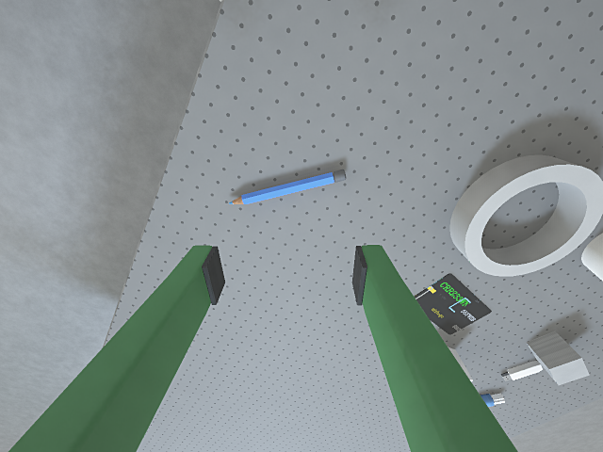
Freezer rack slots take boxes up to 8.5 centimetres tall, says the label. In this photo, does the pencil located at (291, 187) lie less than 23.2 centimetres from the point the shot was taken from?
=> yes
